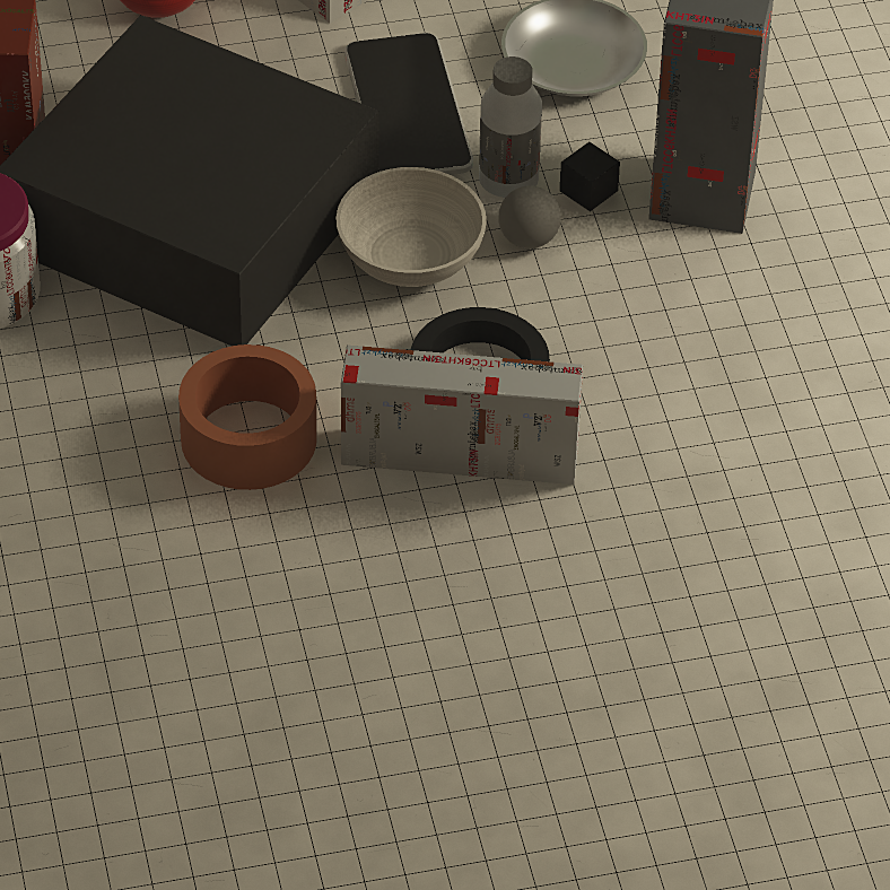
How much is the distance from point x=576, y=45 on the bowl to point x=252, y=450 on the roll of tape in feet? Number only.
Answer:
1.8
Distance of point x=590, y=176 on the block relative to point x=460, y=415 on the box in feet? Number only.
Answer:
1
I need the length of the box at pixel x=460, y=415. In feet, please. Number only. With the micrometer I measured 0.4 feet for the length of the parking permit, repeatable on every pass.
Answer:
0.6
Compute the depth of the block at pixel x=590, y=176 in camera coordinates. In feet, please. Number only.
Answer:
9.9
